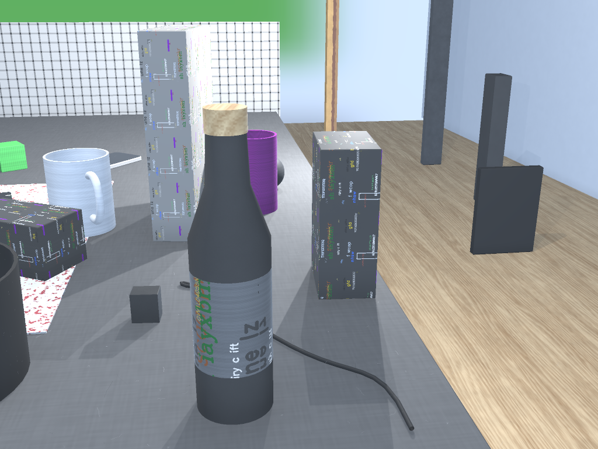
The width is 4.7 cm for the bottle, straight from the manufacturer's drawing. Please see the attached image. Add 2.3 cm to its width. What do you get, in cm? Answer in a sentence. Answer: That would be 7 cm.
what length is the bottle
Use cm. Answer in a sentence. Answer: The span of the bottle along its longest direction is 19 cm.
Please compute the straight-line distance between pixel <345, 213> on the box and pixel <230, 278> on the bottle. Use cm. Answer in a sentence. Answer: The straight-line distance between pixel <345, 213> on the box and pixel <230, 278> on the bottle is 19 cm.
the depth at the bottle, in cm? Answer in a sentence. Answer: The camera is separated from the bottle by 36 cm.
